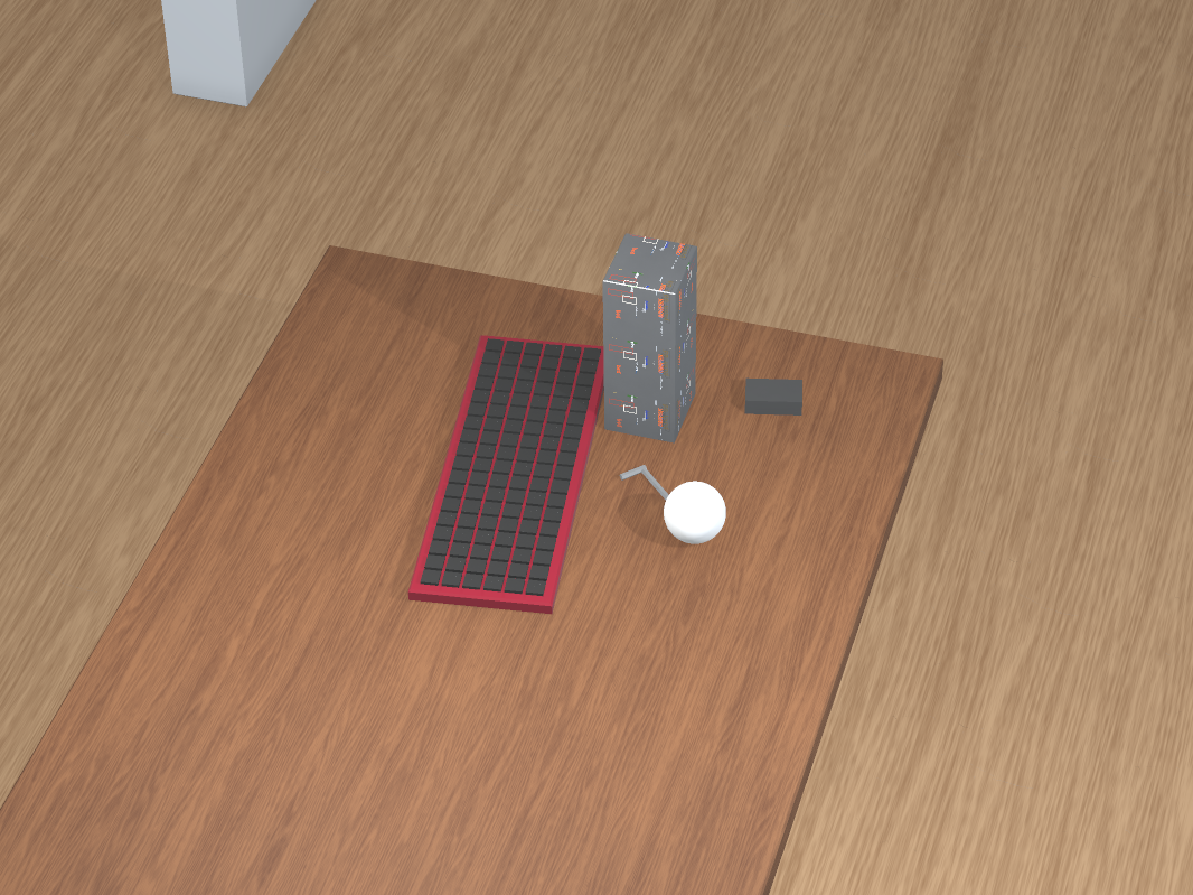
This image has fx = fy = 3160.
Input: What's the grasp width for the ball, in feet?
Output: Looks like 0.2 ft.
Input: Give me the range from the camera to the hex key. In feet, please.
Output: Roughly 9.7 ft.
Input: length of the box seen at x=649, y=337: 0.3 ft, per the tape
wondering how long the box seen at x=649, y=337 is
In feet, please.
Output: It's 0.3 ft long.
